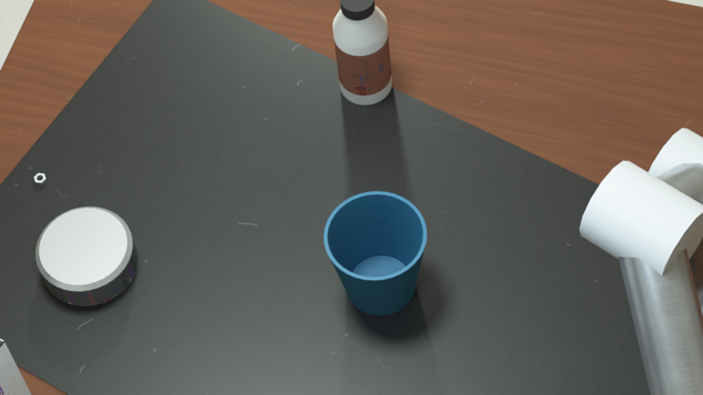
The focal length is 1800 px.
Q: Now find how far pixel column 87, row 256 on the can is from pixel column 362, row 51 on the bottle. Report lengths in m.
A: roughly 0.3 metres
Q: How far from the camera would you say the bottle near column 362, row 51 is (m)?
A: roughly 1.59 metres
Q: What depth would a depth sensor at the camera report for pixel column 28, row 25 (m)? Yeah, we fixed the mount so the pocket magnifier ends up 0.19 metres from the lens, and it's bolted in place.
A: roughly 1.73 metres
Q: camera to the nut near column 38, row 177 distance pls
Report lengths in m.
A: roughly 1.64 metres
